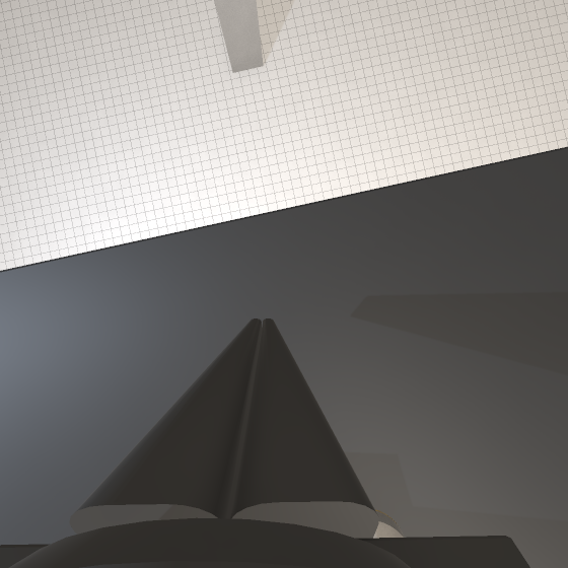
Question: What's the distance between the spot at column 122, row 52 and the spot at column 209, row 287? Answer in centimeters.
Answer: 137.9

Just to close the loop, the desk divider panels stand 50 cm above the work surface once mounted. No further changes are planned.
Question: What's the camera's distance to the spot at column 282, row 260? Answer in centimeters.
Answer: 14.9

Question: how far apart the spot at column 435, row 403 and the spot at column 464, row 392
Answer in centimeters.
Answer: 2

